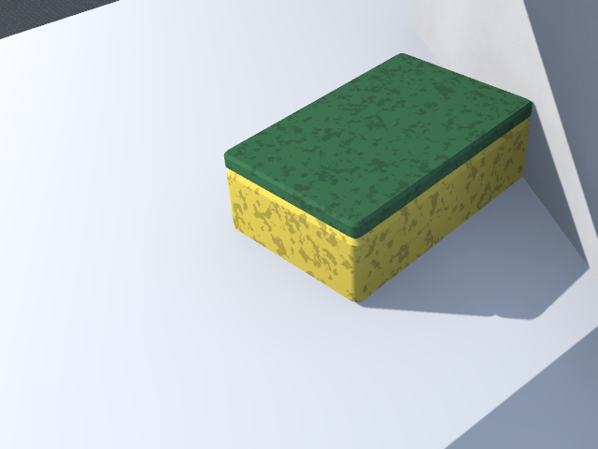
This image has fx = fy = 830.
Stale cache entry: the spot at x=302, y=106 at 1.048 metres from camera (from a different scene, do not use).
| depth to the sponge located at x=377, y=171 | 0.258 metres |
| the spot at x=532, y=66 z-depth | 0.283 metres |
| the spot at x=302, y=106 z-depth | 0.356 metres |
